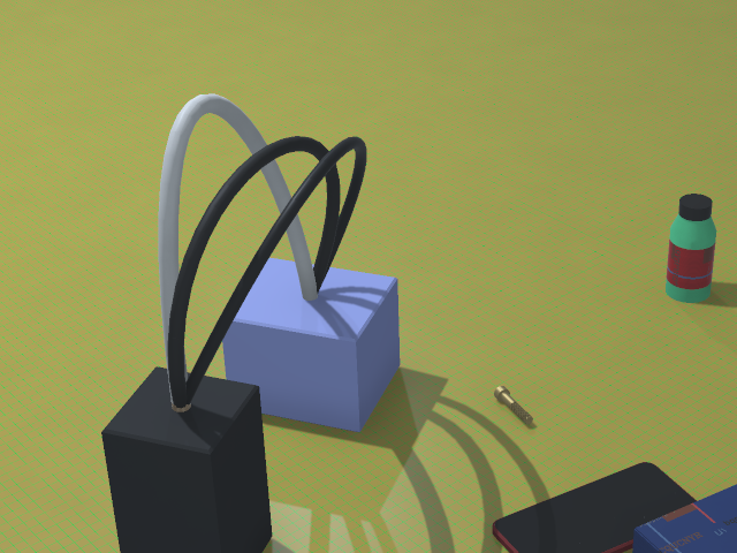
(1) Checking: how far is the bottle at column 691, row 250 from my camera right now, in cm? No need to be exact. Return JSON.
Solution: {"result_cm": 138}
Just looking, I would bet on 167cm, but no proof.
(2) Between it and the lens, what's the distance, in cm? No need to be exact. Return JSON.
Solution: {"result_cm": 138}
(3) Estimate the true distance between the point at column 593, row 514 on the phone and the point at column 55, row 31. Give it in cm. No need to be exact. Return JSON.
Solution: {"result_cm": 122}
